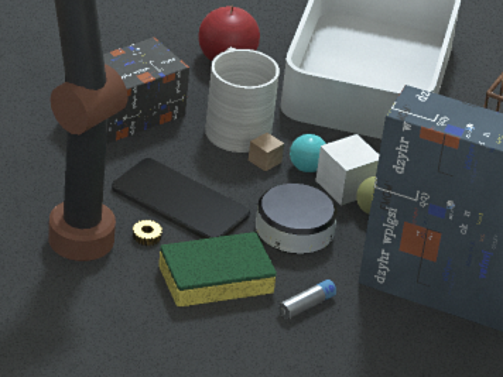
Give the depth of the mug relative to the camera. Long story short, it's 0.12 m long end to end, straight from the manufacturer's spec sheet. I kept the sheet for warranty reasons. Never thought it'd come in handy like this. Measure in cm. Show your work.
Actual size: about 12.0 cm (your figure)
Opposite edges: (235, 151), (247, 49)
Size in pixels = sqrt((247 - 235)^2 + (151 - 49)^2) = 103 px
Focal length: about 2020 px
Depth = focal length * actual size / size in pixels = 2020 * 12.0 / 103 = 235.3 cm
